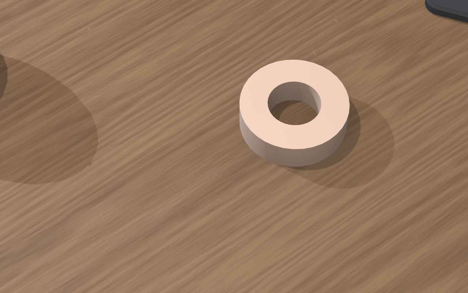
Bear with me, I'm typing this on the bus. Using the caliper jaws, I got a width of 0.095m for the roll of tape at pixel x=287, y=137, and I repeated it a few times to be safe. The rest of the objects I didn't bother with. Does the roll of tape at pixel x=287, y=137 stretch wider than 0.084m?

Yes

